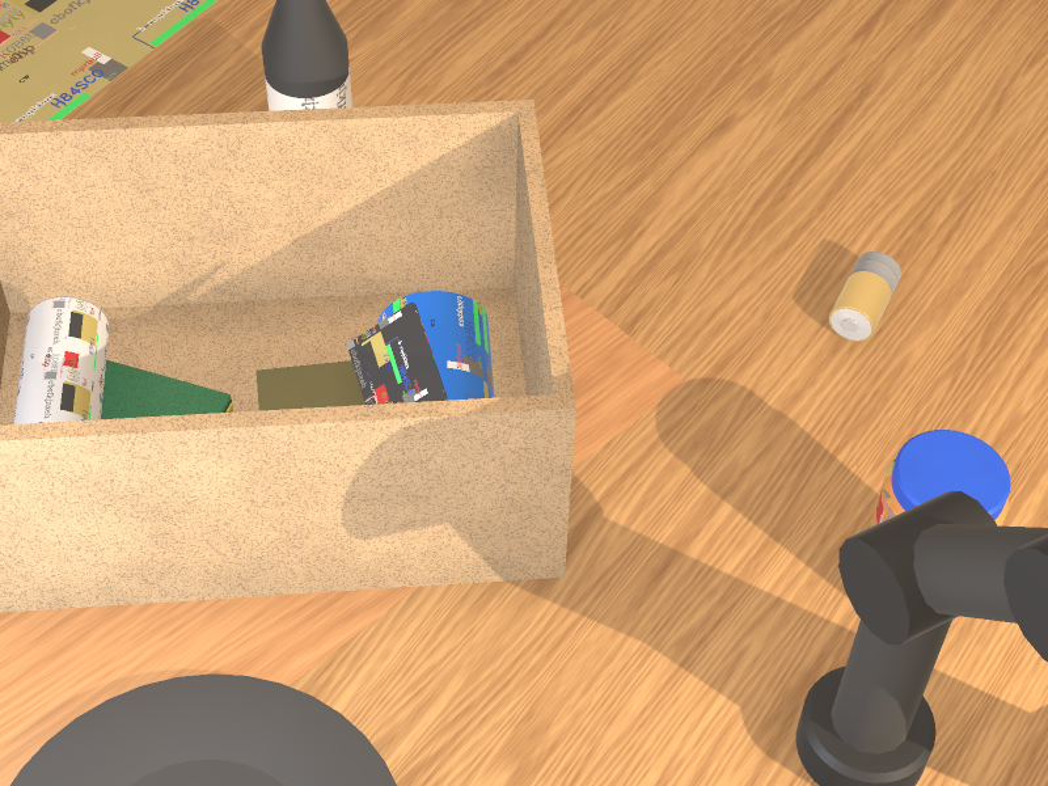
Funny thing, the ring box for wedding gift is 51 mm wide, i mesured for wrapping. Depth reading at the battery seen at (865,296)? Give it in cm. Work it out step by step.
Actual span ≈ 3.1 cm
Endpoints: (845, 286), (885, 306)
Apparent span = √((885 − 845)² + (306 − 286)²) = 45 px
Focal length ≈ 1740 px
Depth = focal length × actual span ÷ apparent span = 1740 × 3.1 ÷ 45 = 119.9 cm
